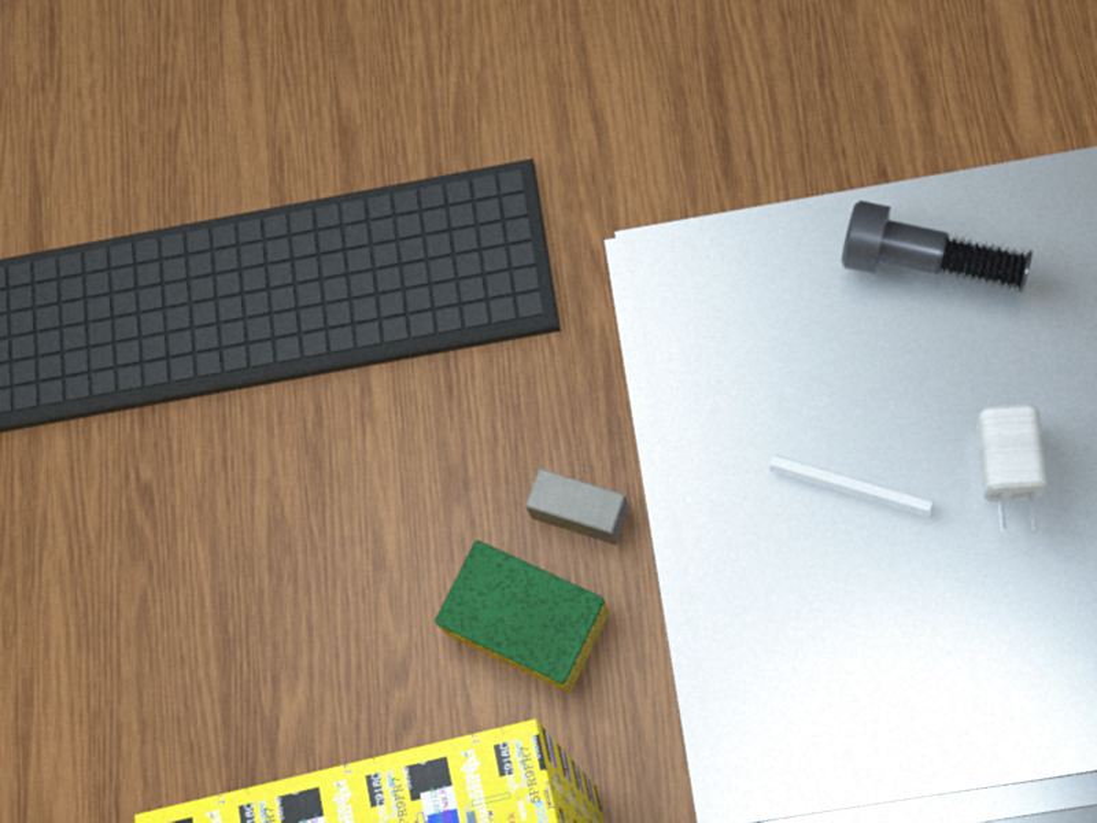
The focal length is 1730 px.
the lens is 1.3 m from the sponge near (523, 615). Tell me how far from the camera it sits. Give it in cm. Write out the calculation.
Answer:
Distance: about 130.0 cm (as stated)
No estimate is needed, so the answer is 130.0 cm.
